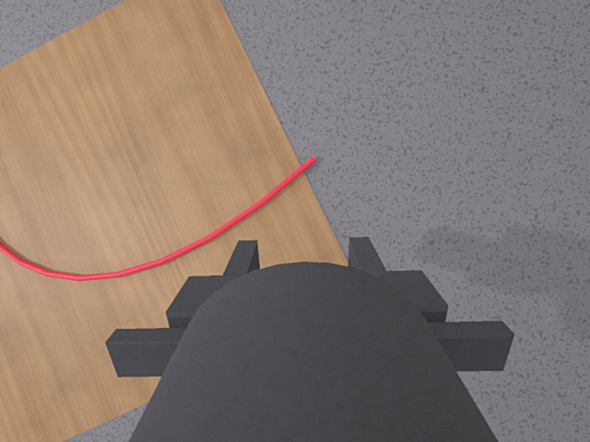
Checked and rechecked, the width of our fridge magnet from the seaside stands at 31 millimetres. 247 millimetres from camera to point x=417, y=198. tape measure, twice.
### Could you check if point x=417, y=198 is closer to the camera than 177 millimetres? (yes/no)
no

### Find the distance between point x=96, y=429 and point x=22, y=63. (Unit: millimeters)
355 millimetres

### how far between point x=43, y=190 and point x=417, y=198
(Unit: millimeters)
346 millimetres

